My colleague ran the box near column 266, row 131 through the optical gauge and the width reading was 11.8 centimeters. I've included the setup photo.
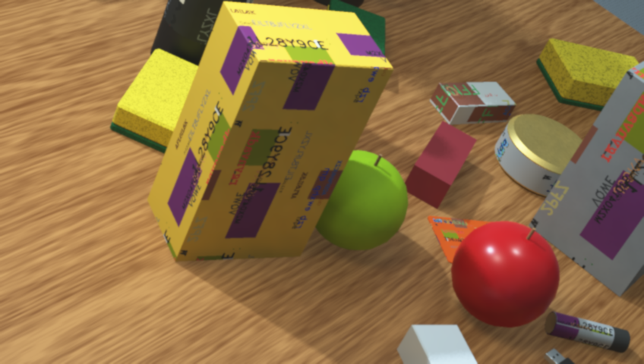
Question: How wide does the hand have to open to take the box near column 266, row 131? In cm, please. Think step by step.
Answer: Actual span = 11.8 cm, as given
No estimate is needed, so the answer is 11.8 cm.
